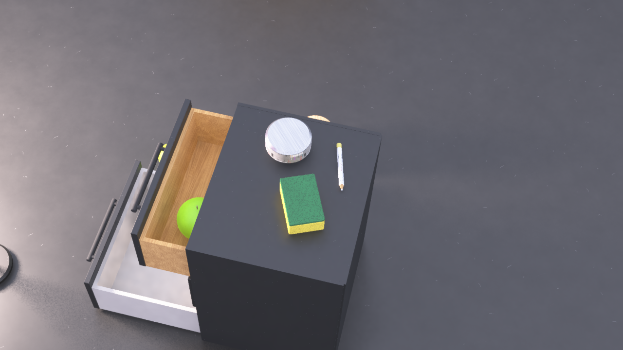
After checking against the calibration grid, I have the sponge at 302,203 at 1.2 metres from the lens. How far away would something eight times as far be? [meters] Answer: 9.6 metres
